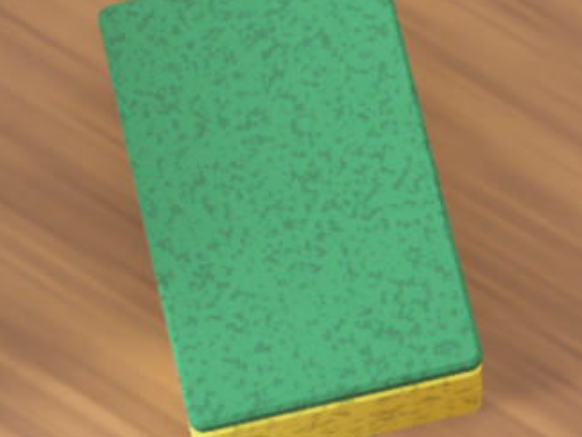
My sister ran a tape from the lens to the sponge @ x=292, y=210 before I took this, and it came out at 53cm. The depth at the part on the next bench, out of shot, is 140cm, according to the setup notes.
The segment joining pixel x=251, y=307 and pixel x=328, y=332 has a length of 1.2cm.
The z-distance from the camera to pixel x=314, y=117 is 53.4cm.
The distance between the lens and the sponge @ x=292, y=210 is 53cm.
